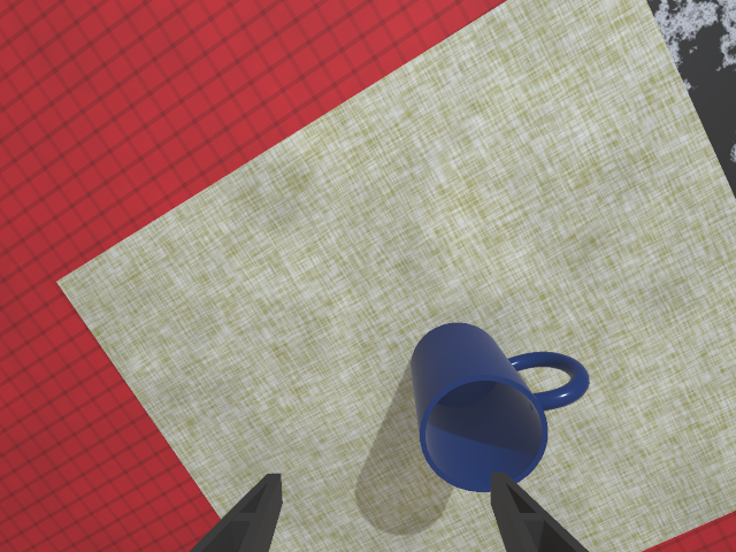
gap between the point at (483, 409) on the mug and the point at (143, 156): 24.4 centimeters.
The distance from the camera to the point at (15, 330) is 28.4 centimeters.
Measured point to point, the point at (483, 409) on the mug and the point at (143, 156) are 24.4 centimeters apart.
